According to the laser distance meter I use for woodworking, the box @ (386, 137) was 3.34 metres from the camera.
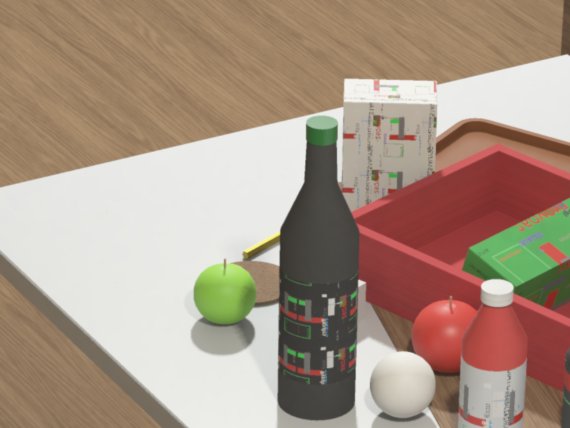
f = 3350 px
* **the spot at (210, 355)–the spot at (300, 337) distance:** 0.16 metres
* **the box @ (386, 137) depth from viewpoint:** 3.34 metres
